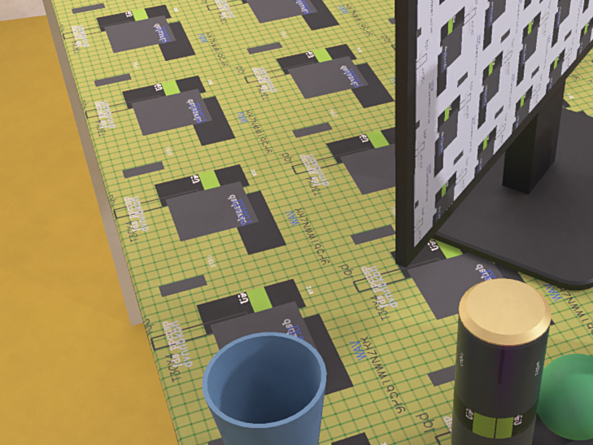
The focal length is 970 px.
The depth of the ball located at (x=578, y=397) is 59.8 cm.
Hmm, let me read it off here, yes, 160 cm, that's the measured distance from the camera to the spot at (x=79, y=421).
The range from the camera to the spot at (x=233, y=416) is 57 cm.
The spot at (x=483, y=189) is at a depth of 75.2 cm.
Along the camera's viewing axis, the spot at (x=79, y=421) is 160 cm out.
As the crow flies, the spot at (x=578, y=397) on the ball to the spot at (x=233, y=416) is 20.2 cm.
